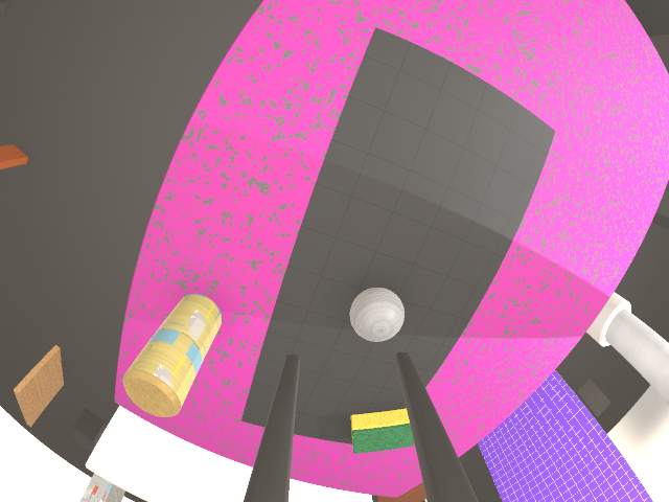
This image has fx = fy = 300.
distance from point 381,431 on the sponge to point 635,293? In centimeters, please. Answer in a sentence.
The Euclidean distance from point 381,431 on the sponge to point 635,293 measures 230.7 centimetres.

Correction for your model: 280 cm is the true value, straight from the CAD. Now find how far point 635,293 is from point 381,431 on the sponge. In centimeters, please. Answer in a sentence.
As the crow flies, point 381,431 on the sponge to point 635,293 is 280 centimetres.

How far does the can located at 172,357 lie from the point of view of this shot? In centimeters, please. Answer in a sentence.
The range from the camera to the can located at 172,357 is 24.6 centimetres.

